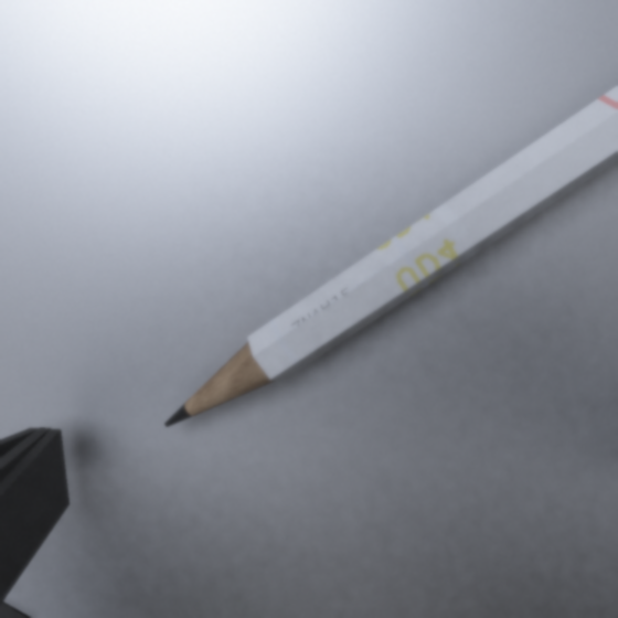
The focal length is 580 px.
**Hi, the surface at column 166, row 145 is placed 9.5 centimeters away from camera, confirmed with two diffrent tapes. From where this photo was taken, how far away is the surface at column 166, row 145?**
9.5 centimeters

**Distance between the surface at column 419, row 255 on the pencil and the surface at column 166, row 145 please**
around 4.5 centimeters

